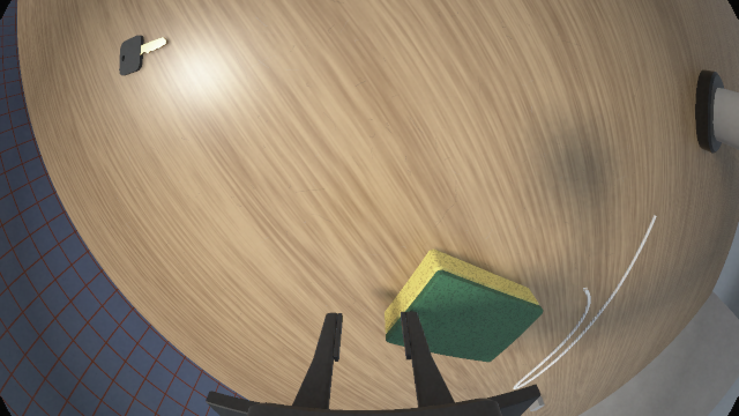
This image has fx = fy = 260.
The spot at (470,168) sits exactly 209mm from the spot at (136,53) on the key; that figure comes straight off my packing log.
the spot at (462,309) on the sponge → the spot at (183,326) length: 247mm
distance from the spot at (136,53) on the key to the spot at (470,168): 209mm
